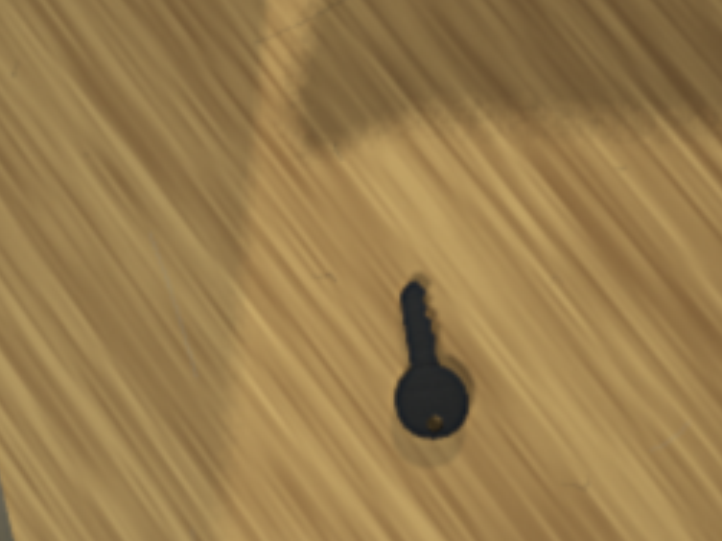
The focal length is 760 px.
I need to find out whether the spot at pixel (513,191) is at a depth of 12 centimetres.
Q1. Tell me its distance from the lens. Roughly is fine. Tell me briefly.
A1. 19 centimetres from the camera.

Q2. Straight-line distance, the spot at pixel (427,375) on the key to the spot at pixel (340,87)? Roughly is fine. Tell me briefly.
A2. About 8 centimetres.

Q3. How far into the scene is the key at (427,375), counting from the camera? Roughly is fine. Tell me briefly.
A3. Around 19 centimetres.

